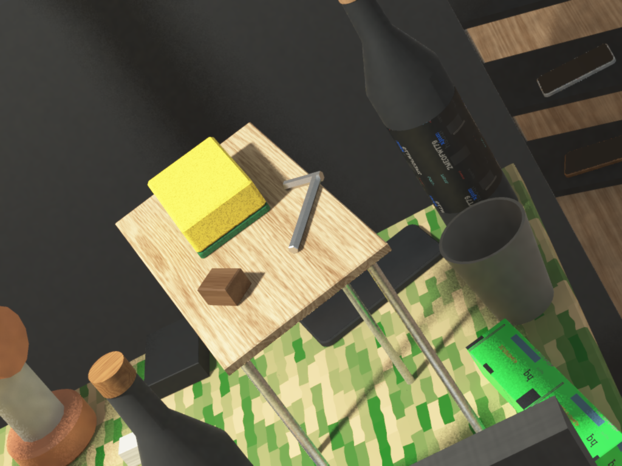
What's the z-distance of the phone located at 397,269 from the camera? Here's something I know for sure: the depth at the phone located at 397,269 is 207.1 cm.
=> 207.1 cm
